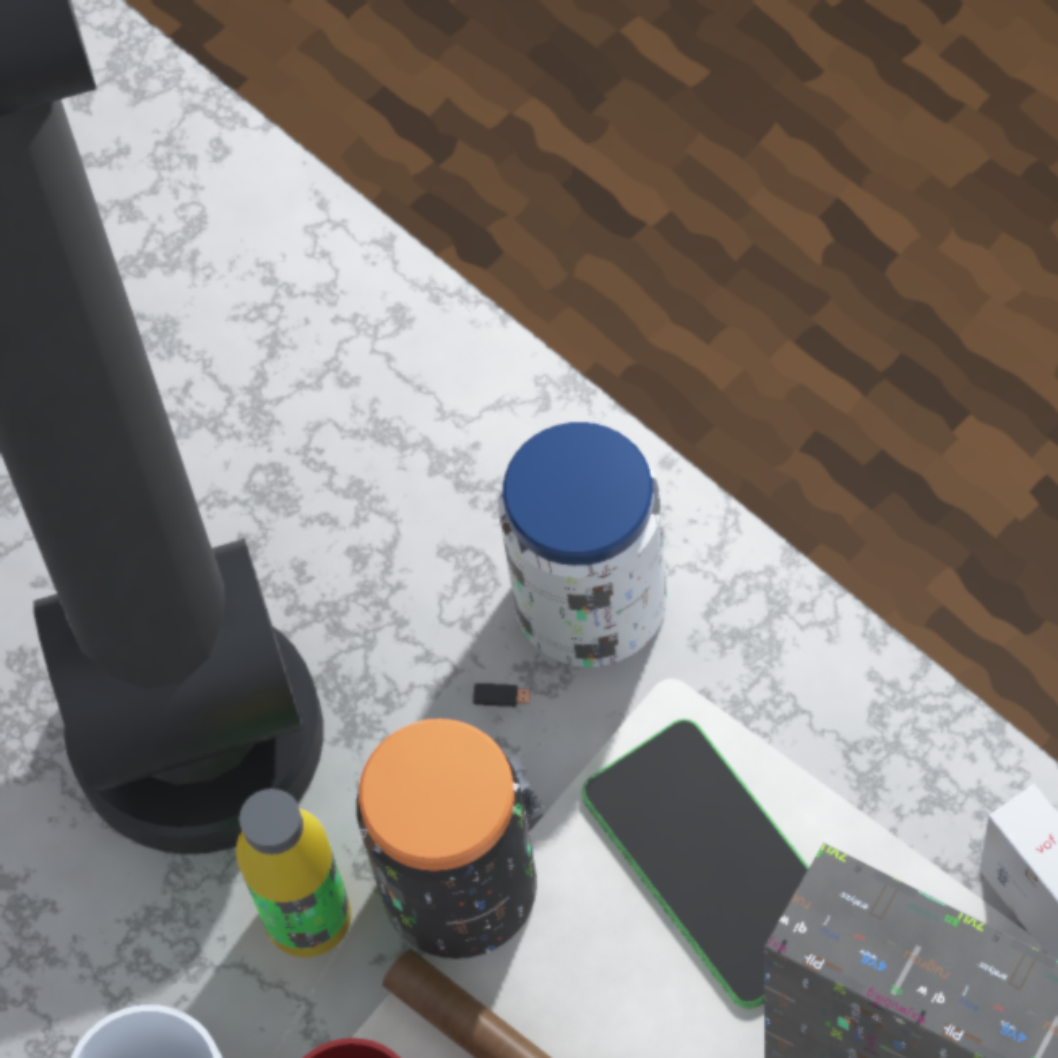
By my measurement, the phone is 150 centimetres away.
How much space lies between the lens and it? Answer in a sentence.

The depth of the phone is 150 centimetres.

